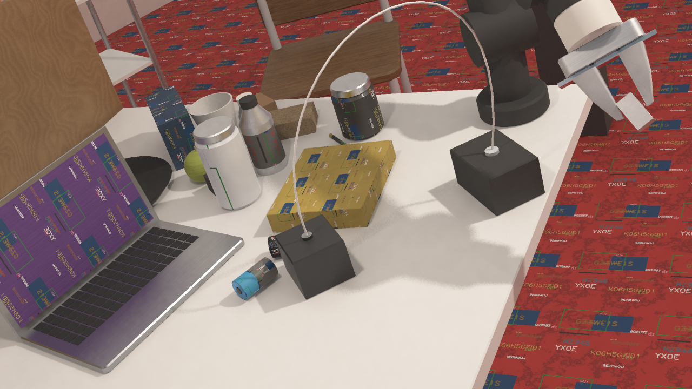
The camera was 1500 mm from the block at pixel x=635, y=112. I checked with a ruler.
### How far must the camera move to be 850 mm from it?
That would be 650 mm.

